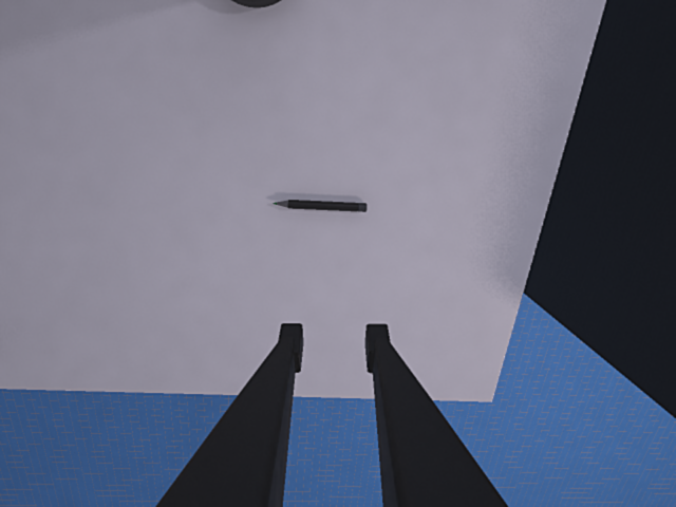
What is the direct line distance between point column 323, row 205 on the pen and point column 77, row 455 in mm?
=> Approximately 1722 mm
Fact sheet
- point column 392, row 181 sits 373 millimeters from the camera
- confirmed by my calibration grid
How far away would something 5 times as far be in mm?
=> 1865 mm
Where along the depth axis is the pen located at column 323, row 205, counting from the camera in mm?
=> Approximately 368 mm
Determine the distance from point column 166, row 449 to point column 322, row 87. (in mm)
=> Approximately 1620 mm
